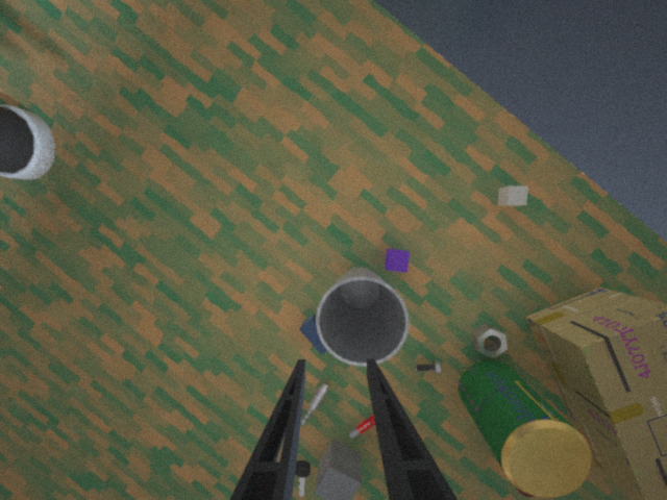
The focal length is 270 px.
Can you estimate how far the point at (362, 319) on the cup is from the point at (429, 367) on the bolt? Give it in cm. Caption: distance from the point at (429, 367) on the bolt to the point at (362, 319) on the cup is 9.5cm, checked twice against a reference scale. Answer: 9.5cm
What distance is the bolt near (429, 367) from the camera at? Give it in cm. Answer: about 28.1cm
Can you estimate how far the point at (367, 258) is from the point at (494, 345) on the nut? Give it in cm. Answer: about 15.9cm
